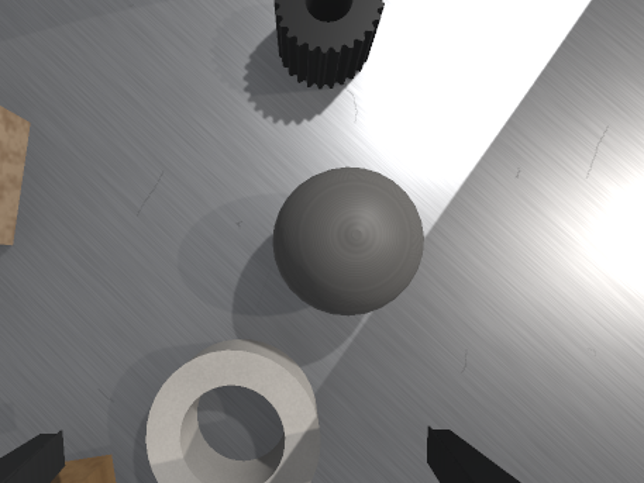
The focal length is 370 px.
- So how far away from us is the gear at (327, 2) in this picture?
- Depth: 5 inches.
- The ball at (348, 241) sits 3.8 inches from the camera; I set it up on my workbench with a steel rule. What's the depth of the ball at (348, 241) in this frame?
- It's 3.8 inches, as stated.
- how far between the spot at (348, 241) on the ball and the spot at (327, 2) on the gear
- It comes to 3.7 inches.
